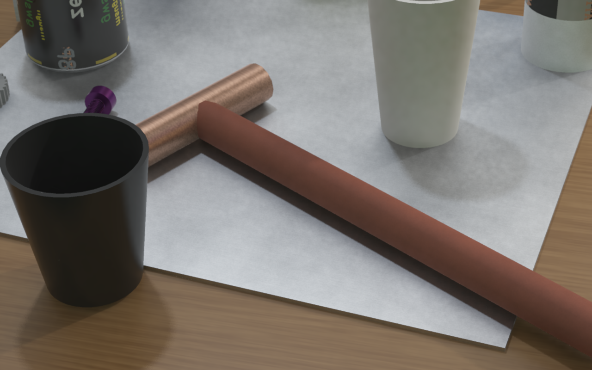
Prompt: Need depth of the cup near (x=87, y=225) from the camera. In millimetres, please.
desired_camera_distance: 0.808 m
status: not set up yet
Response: 642

